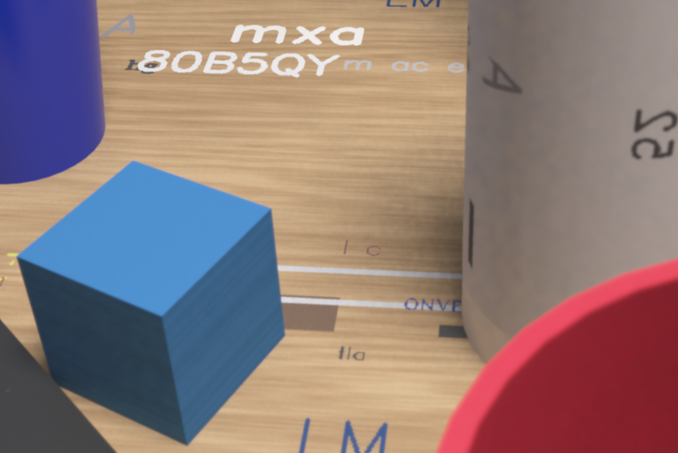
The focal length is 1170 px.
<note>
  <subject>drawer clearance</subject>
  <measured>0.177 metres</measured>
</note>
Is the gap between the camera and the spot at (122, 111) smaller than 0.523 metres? Yes.
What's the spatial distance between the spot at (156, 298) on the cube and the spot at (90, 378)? Roughly 0.038 metres.
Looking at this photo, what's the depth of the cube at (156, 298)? Roughly 0.239 metres.
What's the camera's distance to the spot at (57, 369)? Roughly 0.271 metres.
